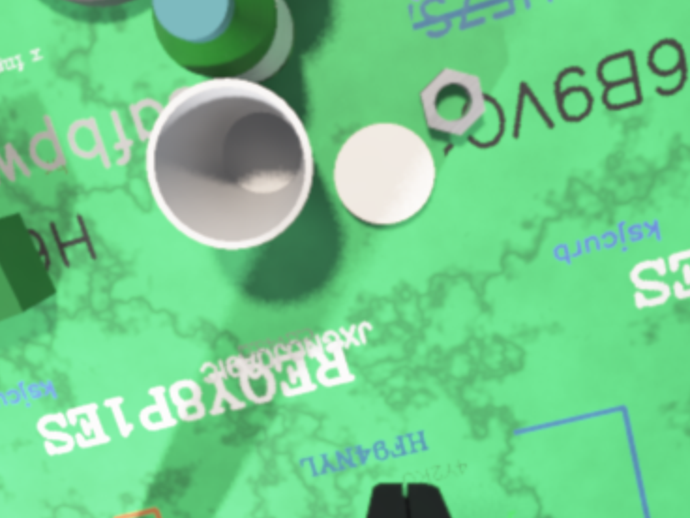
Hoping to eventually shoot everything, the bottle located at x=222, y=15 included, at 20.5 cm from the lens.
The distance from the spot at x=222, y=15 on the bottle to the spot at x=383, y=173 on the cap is 15.7 cm.
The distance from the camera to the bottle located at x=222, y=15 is 28.5 cm.
